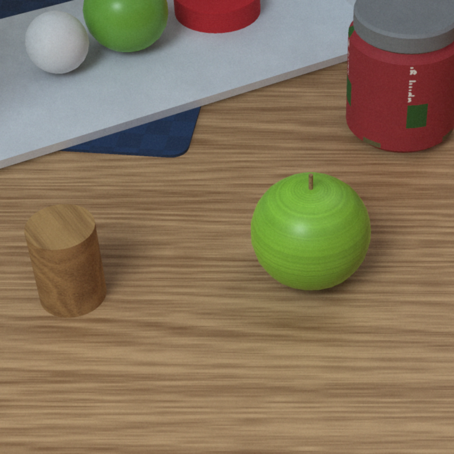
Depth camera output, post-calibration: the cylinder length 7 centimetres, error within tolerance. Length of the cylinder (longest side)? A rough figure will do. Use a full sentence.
The overall length of the cylinder works out to 7 centimetres.

